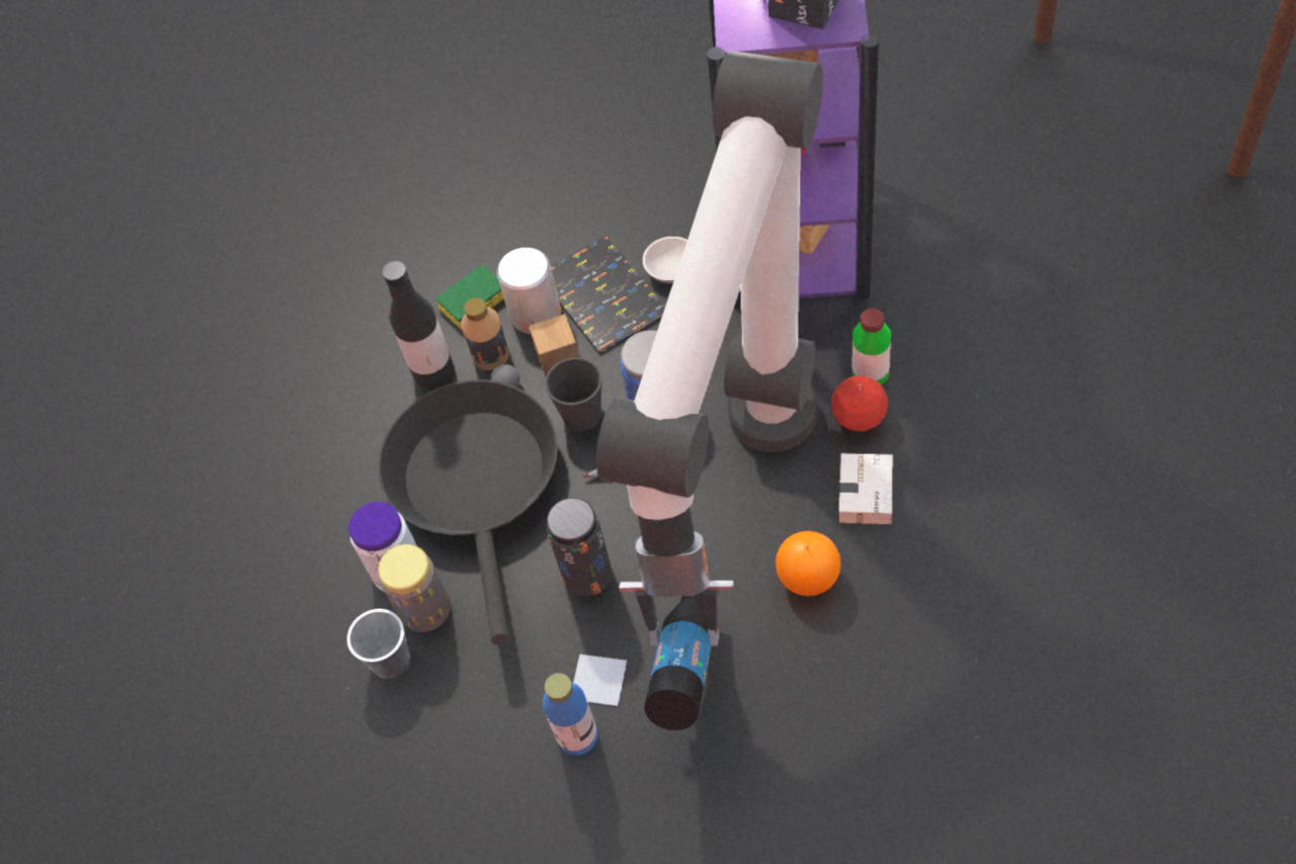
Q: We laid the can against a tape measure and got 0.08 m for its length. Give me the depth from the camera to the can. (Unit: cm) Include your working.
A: Real span = 8.0 cm (as stated)
Edges: (517, 249), (538, 322)
Span in the image = √((538 − 517)² + (322 − 249)²) = 76 px
Focal length ≈ 1500 px
Depth = focal length × real span ÷ span in the image = 1500 × 8.0 ÷ 76 = 157.9 cm
